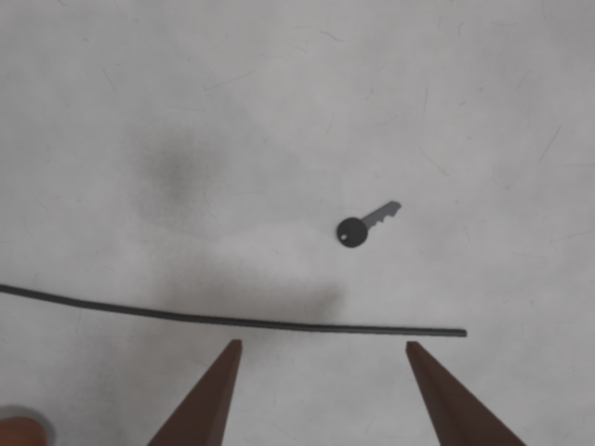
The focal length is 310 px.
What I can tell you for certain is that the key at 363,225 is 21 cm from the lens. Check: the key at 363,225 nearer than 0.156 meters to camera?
No
